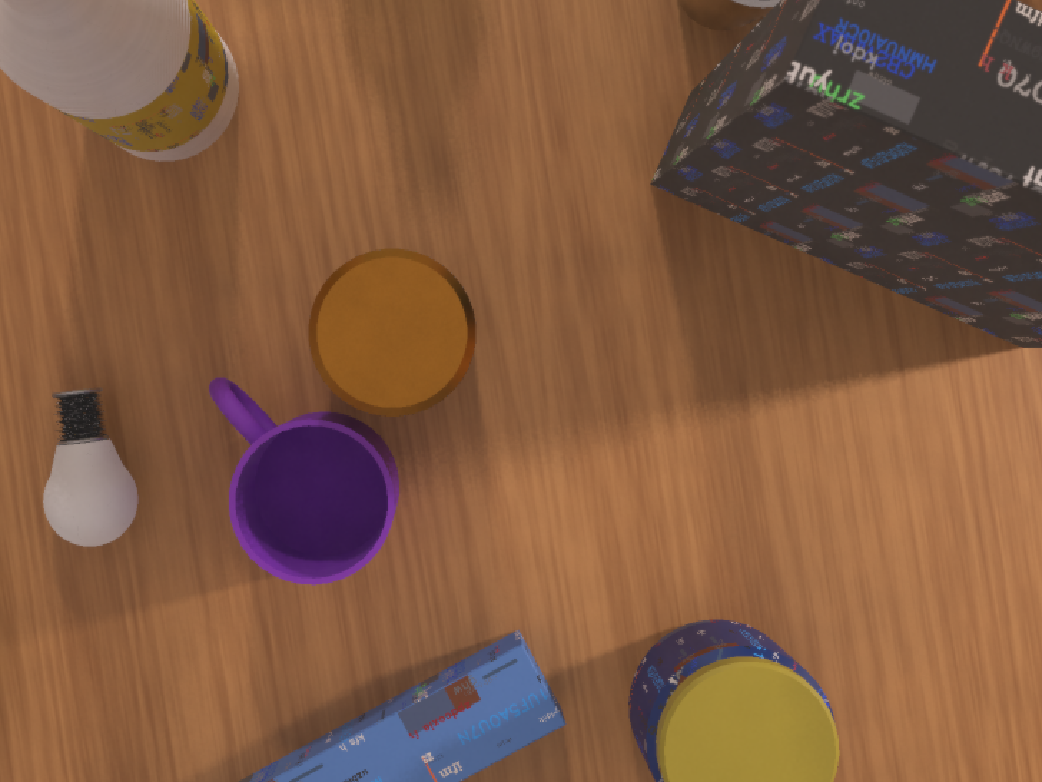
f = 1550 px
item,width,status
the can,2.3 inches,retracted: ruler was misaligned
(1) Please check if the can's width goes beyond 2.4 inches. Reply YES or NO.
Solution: YES.
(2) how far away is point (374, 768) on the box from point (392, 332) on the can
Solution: I'd say 8.8 inches.
